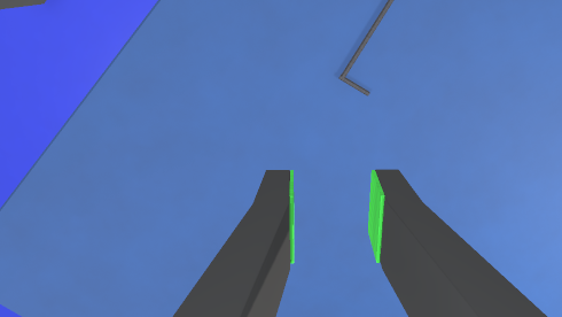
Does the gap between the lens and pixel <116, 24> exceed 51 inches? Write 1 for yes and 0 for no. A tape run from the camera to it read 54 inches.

1

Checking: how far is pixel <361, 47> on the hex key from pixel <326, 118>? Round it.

Around 3 inches

